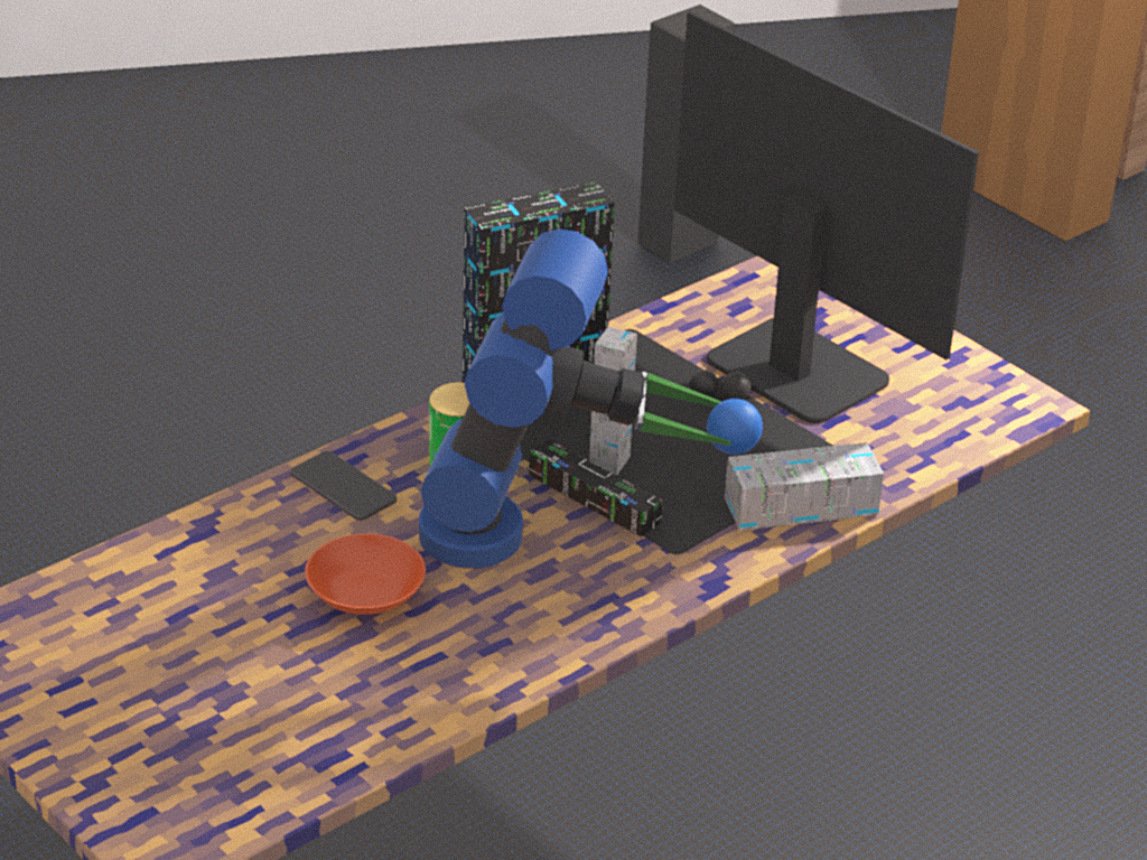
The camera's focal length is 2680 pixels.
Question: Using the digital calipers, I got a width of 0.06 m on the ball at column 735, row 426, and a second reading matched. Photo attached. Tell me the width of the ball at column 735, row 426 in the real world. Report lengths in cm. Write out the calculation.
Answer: Actual span: about 6.0 cm, as given
No estimate is needed, so the answer is 6.0 cm.
